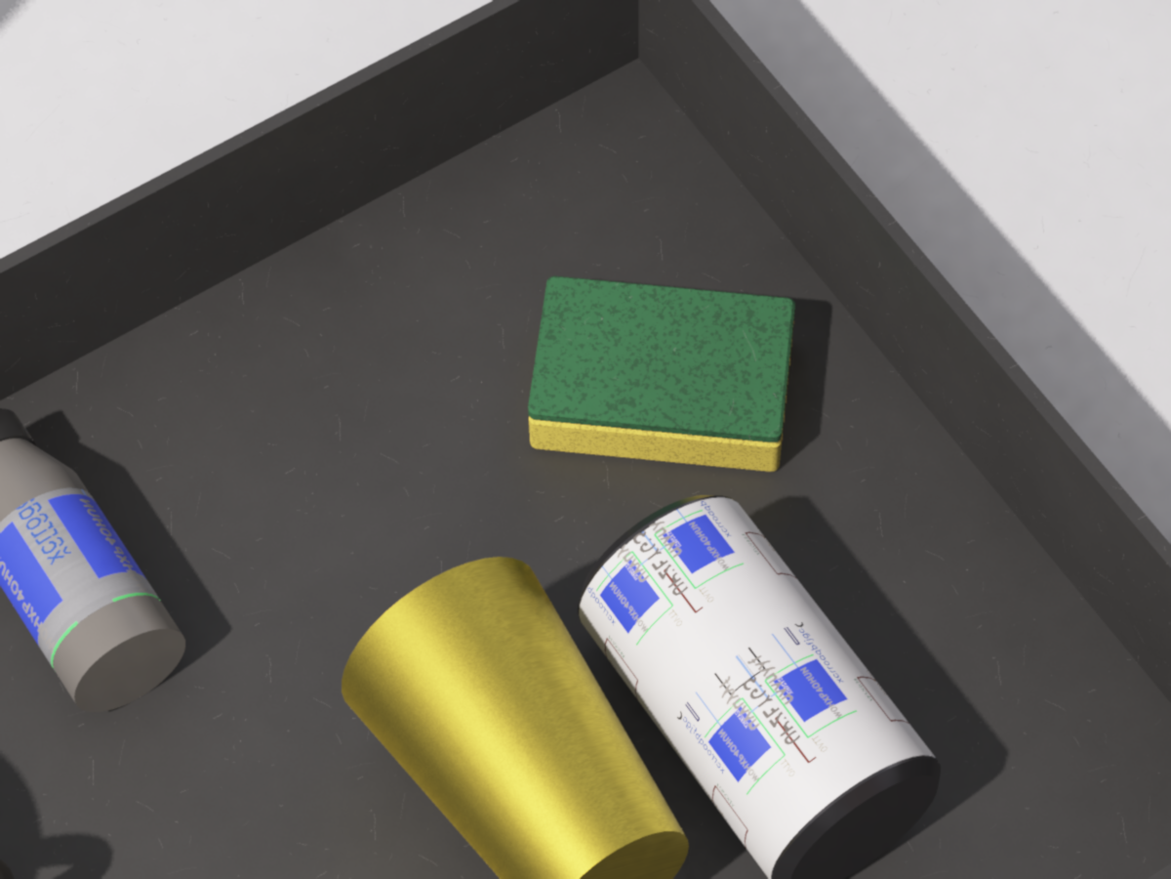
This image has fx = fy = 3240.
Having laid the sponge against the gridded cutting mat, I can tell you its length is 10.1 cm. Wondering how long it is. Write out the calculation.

Physical size ~ 10.1 cm (given)
So the length is 10.1 cm.
